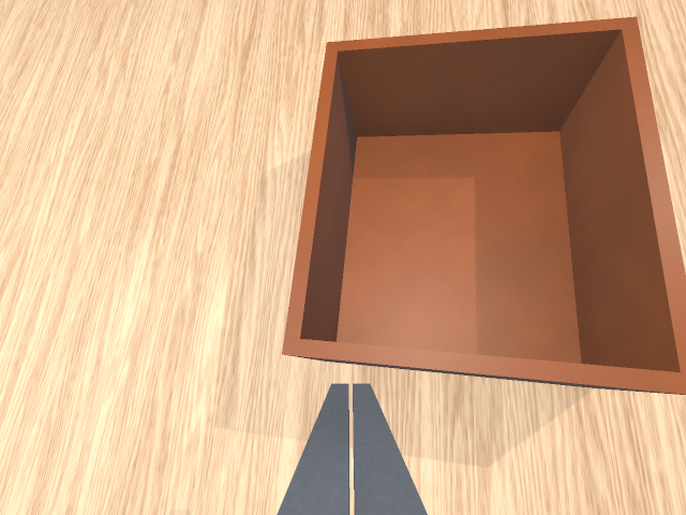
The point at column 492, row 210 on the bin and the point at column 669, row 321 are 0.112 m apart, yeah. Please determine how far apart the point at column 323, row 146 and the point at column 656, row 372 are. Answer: roughly 0.156 m
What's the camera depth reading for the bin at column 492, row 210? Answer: roughly 0.222 m
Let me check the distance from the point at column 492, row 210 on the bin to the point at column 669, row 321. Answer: 0.112 m
